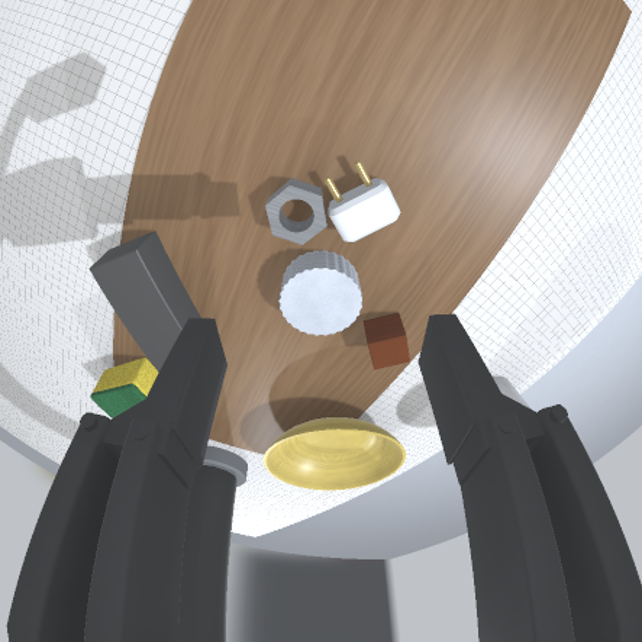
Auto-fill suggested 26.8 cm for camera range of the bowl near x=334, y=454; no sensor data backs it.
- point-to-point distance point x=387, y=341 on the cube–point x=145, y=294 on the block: 16.6 cm
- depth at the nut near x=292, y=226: 18.7 cm
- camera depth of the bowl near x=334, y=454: 36.8 cm
